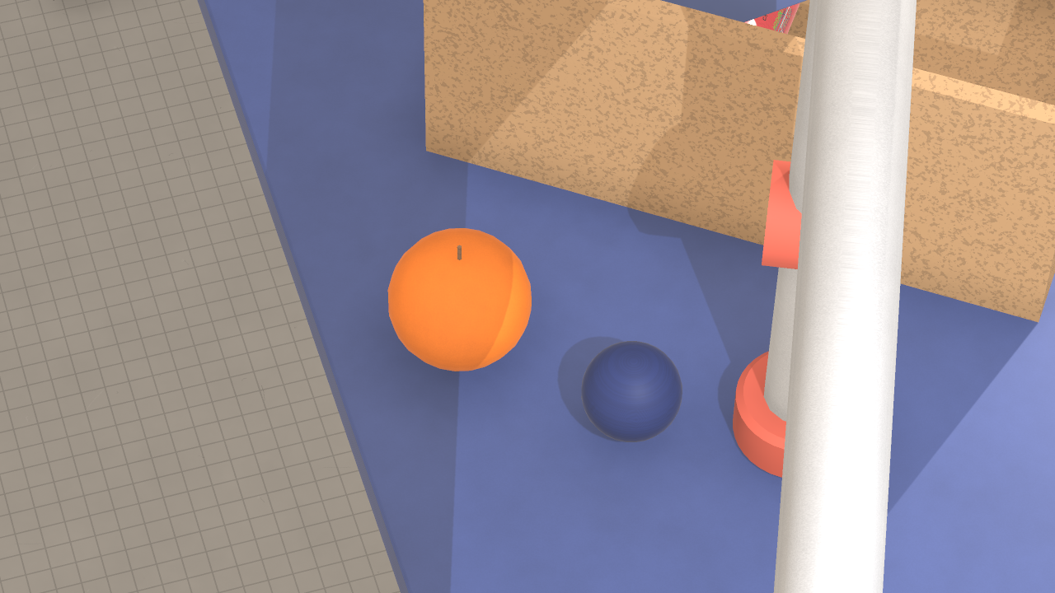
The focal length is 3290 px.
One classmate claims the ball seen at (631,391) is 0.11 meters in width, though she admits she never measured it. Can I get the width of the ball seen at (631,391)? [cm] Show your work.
Depth ≈ 182.7 cm
Edge pixels: (596, 427), (667, 356)
Size in pixels = √((667 − 596)² + (427 − 356)²) = 100 px
True size = depth × size in pixels / focal length = 182.7 × 100 / 3290 = 5.6 cm
